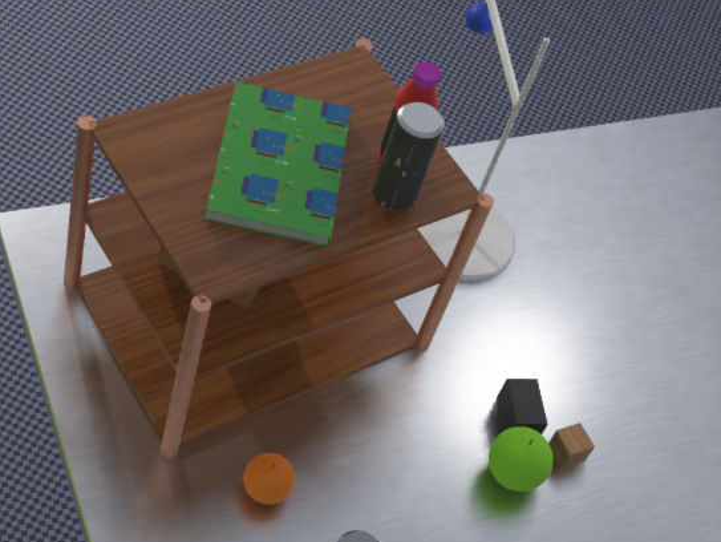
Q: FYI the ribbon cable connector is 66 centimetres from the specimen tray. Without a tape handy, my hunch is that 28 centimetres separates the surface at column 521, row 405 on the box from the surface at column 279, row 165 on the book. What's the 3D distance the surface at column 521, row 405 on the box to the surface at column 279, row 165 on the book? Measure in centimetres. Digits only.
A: 47
